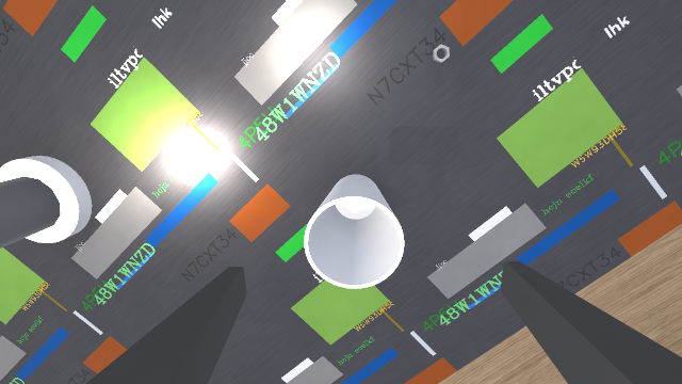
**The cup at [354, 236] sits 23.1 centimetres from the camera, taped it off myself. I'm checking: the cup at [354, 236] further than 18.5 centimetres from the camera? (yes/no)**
yes

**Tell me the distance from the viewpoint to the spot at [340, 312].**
28.2 centimetres

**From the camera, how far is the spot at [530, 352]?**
86.7 centimetres

